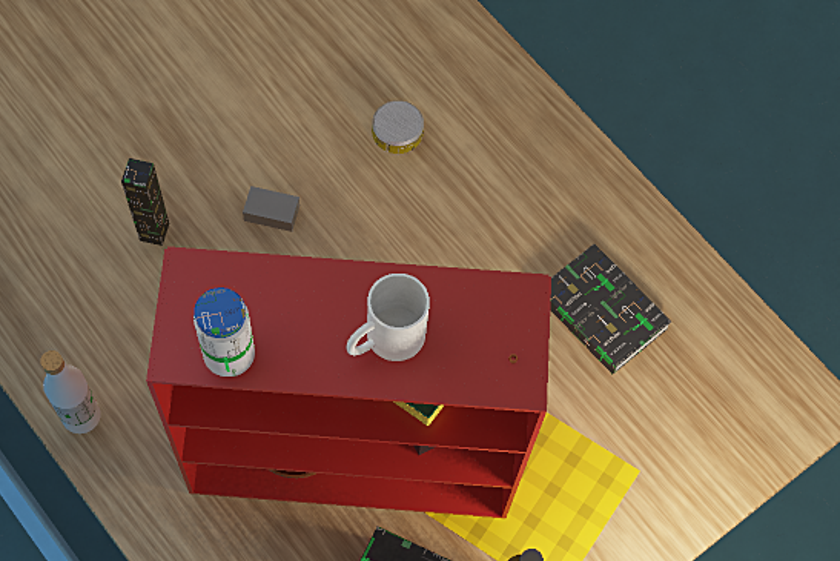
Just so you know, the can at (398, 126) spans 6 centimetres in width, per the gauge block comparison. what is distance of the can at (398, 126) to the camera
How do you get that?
Real size = 6.0 cm (as stated)
Edge pixels: (372, 126), (423, 126)
Apparent size = 423 - 372 = 51 px
Focal length ≈ 1440 px
Depth = focal length × real size / apparent size = 1440 × 6.0 / 51 = 169.4 cm
